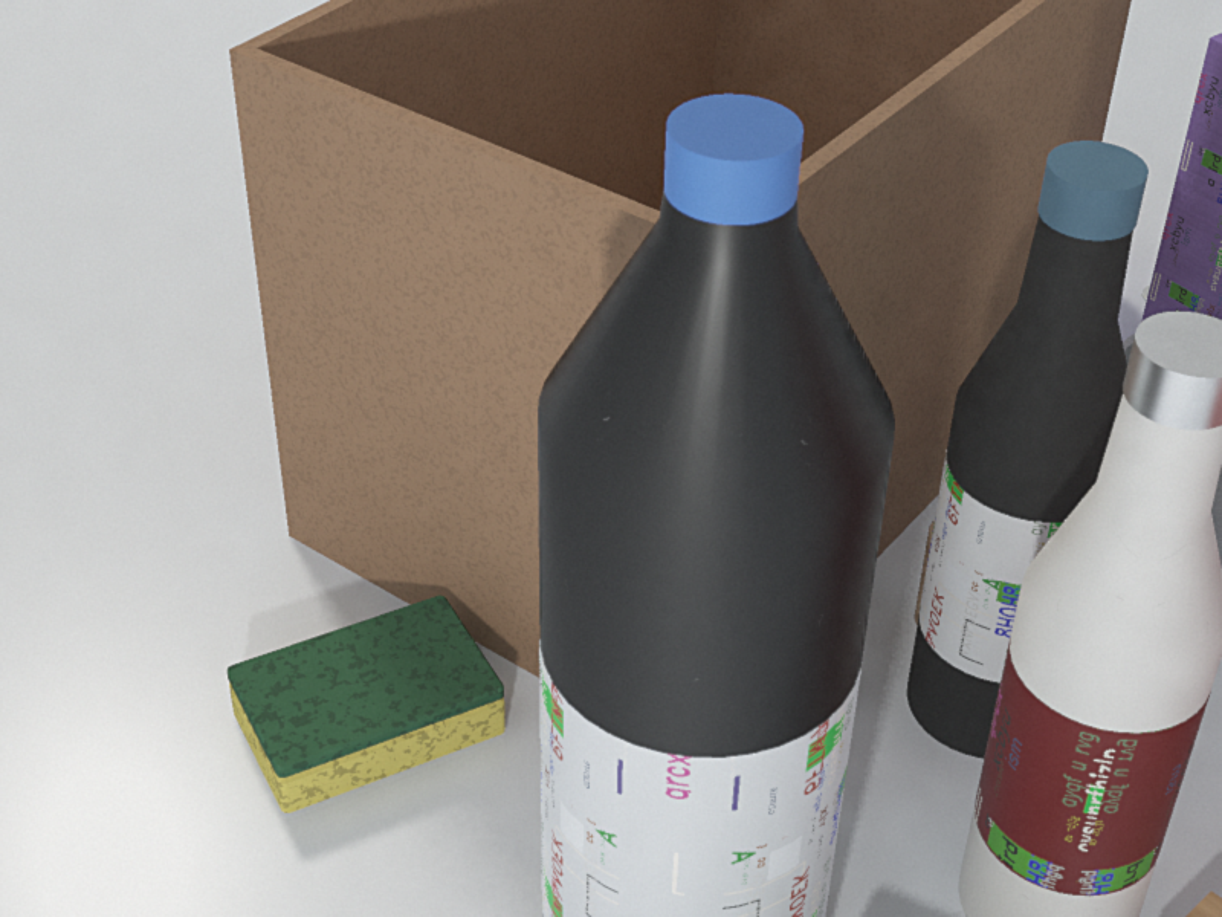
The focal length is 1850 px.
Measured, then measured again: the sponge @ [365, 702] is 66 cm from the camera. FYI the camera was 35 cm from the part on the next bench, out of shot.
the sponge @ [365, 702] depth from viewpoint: 66 cm.
